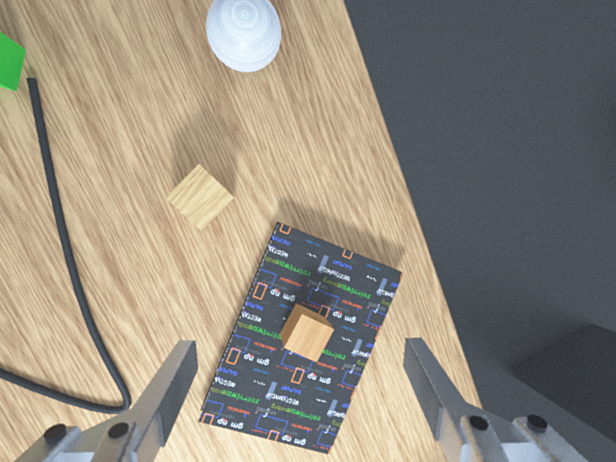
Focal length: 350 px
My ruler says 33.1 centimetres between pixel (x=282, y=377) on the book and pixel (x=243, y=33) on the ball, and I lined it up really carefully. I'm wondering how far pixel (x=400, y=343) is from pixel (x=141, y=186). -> 33.5 centimetres
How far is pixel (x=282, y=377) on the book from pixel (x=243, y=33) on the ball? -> 33.1 centimetres
